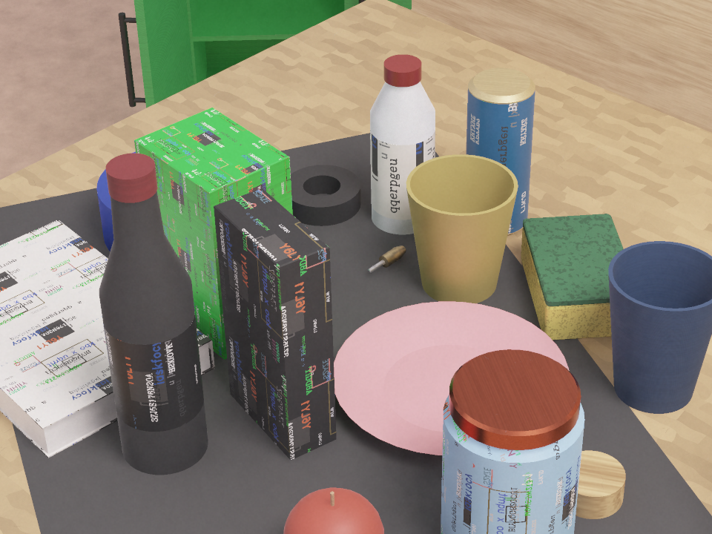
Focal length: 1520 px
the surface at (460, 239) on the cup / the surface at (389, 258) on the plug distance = 10 cm
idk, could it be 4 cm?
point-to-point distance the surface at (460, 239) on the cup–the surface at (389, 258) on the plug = 10 cm
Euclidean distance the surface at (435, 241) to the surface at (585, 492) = 25 cm
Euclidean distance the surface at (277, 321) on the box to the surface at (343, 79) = 54 cm
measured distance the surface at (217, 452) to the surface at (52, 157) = 43 cm
